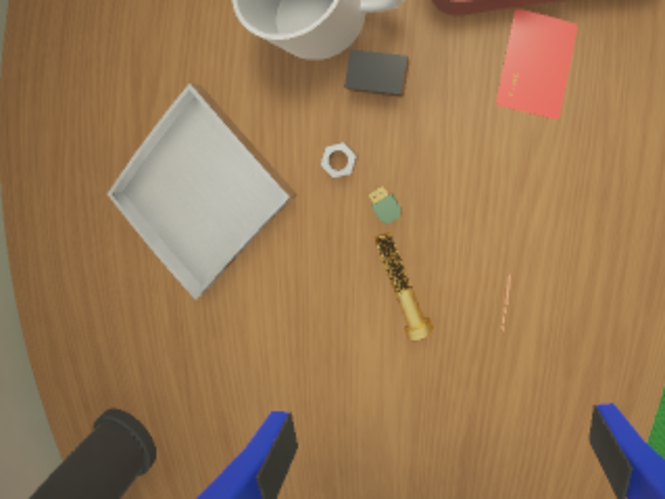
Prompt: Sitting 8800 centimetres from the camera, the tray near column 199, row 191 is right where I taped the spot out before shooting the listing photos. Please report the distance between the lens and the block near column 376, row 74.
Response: 34 centimetres

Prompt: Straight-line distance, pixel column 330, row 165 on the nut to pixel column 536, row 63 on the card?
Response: 18.8 centimetres

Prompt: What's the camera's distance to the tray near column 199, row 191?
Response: It looks closer to 42 centimetres, so I'd double-check that 8800 centimetres.

